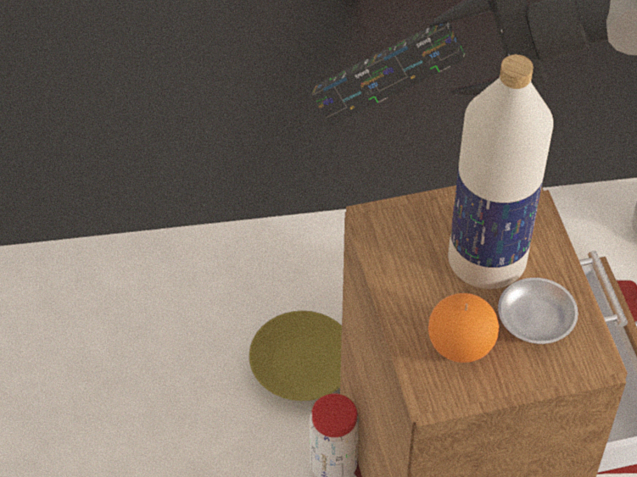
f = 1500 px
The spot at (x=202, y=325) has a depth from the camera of 2.14 m.
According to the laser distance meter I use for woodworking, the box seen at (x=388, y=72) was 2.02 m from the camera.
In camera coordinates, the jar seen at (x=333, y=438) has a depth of 1.95 m.
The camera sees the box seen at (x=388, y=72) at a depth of 2.02 m.
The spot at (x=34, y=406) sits 2.12 m from the camera.
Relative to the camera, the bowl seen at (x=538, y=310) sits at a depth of 1.69 m.
